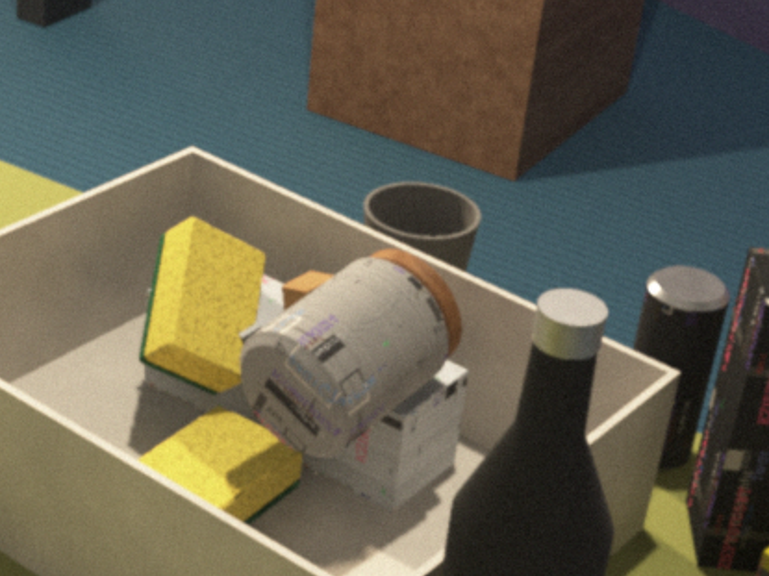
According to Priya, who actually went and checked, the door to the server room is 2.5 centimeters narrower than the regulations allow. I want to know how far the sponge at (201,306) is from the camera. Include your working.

True size: about 6.9 cm
Opposite edges: (151, 296), (257, 315)
Size in pixels = sqrt((257 - 151)^2 + (315 - 296)^2) = 108 px
Focal length: about 1720 px
Distance from the camera = focal length * true size / size in pixels = 1720 * 6.9 / 108 = 109.9 cm
